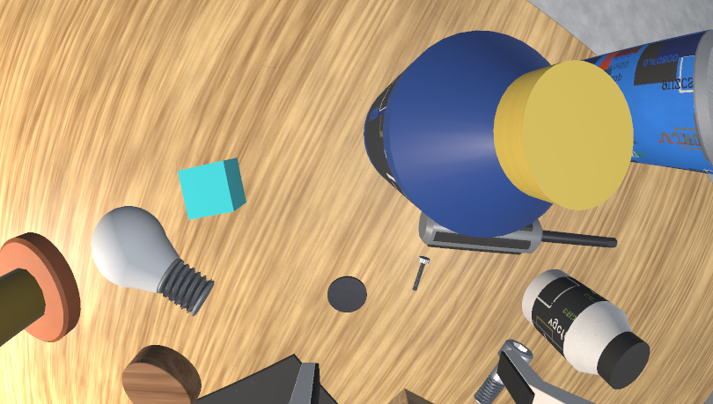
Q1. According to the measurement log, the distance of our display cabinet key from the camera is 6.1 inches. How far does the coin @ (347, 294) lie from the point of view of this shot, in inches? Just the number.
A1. 8.7

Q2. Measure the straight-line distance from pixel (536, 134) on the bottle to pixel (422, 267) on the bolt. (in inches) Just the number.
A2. 6.5

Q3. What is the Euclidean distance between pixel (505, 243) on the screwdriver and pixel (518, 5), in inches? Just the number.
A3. 6

